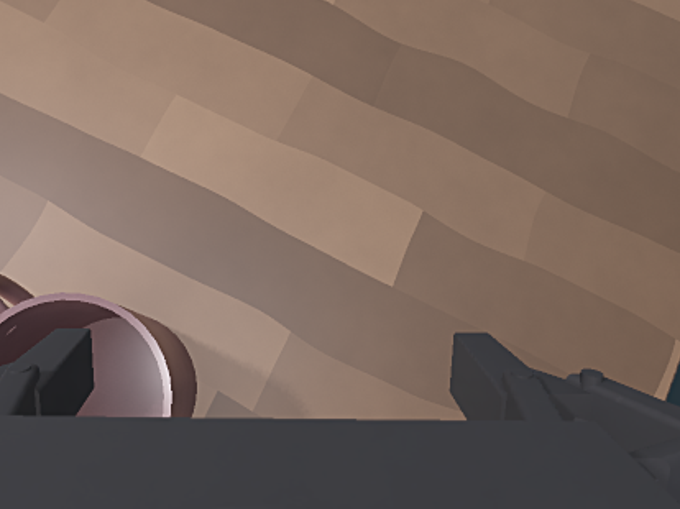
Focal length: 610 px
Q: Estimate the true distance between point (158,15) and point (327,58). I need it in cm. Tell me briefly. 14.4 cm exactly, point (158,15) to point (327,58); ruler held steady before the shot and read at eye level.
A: I'll go with the given 14.4 cm.
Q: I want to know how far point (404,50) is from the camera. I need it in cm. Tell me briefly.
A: The depth is 50.8 cm.
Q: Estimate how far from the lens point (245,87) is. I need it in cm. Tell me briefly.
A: Depth: 48.4 cm.
